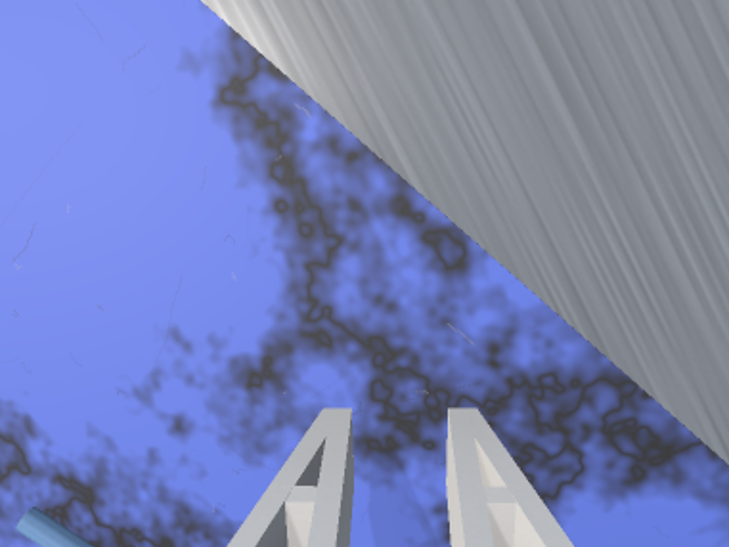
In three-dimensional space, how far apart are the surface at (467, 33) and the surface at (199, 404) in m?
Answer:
0.083 meters
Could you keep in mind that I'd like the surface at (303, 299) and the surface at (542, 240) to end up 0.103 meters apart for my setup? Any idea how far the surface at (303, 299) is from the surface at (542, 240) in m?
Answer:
0.043 meters
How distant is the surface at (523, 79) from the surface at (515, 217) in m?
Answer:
0.021 meters
